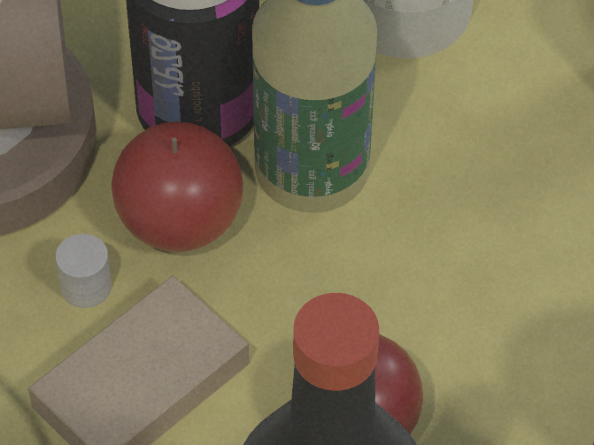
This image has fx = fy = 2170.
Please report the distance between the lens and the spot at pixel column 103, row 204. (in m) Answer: 1.15
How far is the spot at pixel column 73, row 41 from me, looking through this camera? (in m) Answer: 1.211
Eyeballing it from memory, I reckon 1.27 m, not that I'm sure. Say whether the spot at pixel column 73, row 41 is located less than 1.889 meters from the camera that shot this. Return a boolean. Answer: True
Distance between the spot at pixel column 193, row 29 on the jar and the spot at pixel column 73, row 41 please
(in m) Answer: 0.155
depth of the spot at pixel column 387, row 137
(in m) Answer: 1.176
